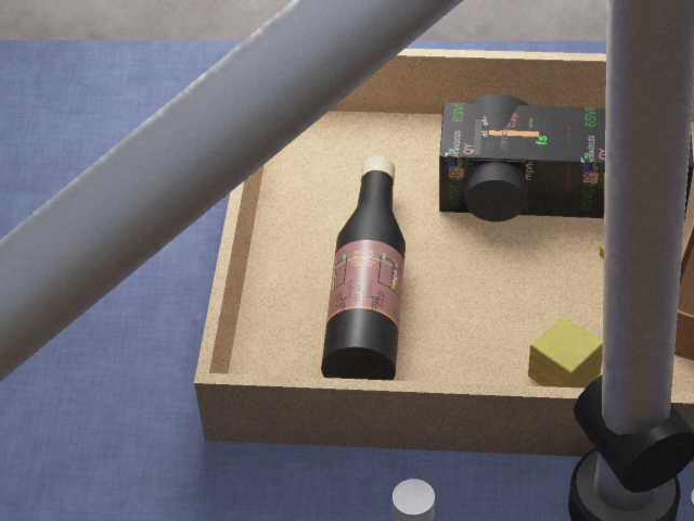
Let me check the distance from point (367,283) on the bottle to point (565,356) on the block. That's roughly 0.171 m.
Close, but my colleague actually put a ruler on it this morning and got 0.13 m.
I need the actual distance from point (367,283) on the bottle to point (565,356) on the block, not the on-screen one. It comes to 0.13 m.
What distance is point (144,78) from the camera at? 1.161 m from the camera.
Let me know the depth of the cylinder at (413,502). 0.878 m.
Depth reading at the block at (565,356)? The camera is 0.922 m from the block at (565,356).
